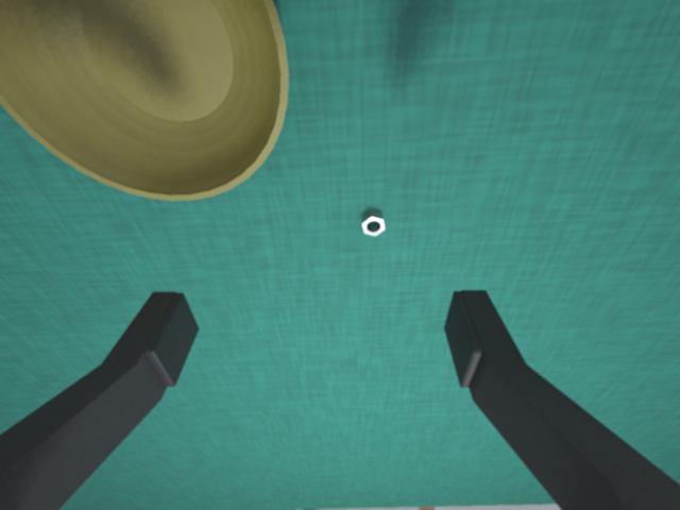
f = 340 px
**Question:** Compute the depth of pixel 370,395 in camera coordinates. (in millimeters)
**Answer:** roughly 358mm

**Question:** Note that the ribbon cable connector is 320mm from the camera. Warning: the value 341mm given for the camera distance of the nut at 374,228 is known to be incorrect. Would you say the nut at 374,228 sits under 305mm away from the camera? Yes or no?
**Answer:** yes

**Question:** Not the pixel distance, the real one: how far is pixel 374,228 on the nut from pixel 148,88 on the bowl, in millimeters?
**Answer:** roughly 138mm

